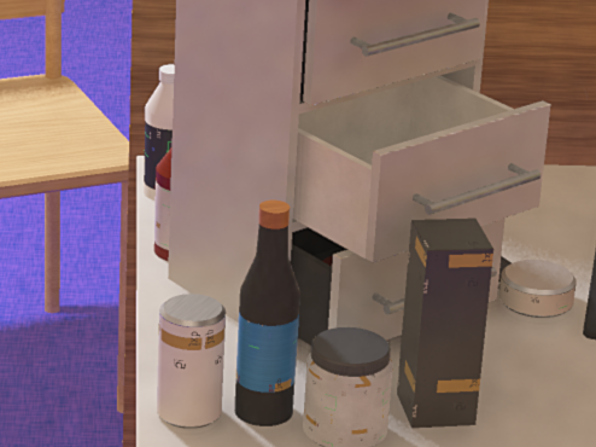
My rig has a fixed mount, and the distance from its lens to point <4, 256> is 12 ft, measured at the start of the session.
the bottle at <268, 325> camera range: 6.1 ft.
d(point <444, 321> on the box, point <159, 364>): 0.8 ft.
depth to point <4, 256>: 12 ft.
